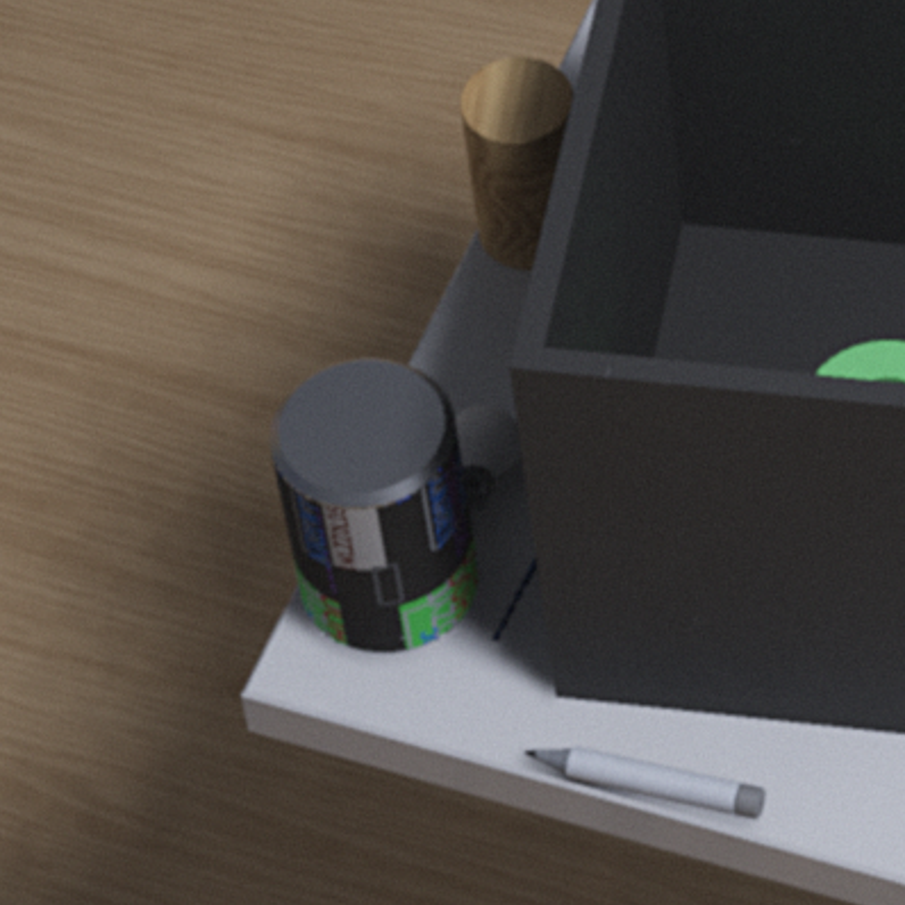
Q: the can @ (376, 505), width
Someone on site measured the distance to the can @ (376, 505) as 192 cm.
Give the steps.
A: Depth = 192.0 cm, as given
Endpoints: (287, 524), (466, 488)
Apparent size = √((466 − 287)² + (524 − 488)²) = 183 px
Focal length ≈ 4810 px
Physical size = depth × apparent size ÷ focal length = 192.0 × 183 ÷ 4810 = 7.3 cm
